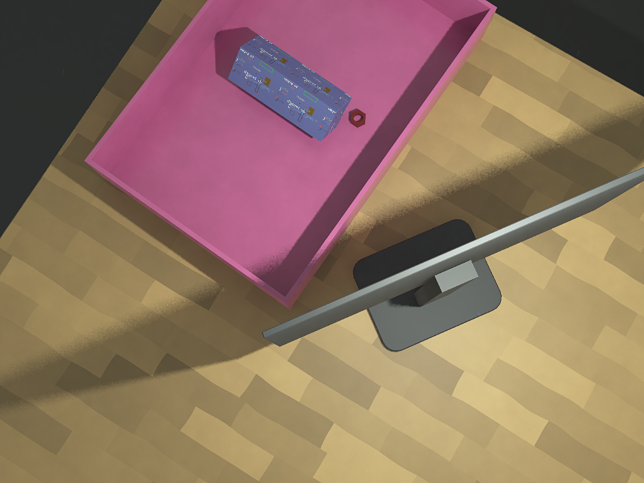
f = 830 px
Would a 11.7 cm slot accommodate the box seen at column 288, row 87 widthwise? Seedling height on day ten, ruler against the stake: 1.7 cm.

Yes

